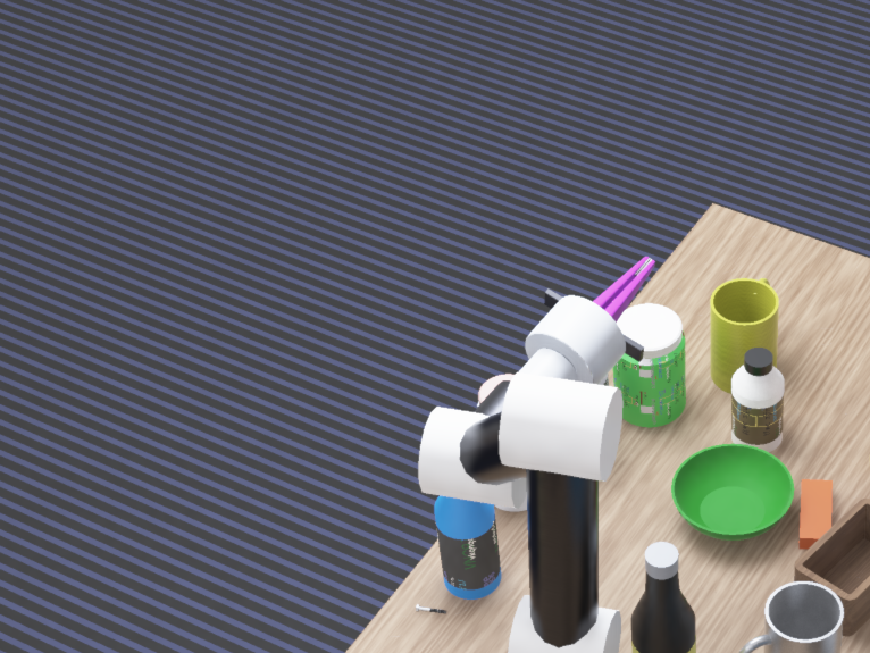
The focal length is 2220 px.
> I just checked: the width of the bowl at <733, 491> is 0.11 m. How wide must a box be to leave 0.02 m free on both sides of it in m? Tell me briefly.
That comes to 0.15 m.
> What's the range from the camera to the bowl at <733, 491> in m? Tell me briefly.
2.03 m.
